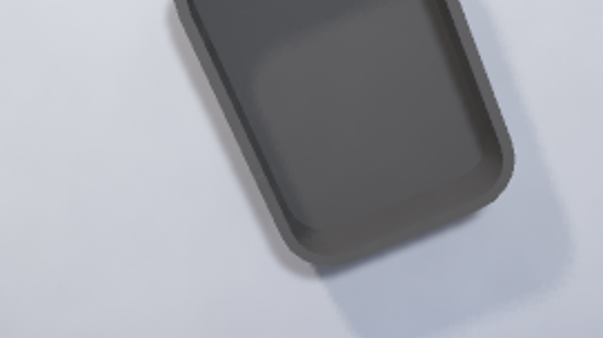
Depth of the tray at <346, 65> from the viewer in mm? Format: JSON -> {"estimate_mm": 404}
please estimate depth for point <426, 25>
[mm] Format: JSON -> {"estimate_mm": 401}
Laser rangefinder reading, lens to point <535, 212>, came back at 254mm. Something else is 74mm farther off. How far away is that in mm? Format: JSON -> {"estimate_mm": 328}
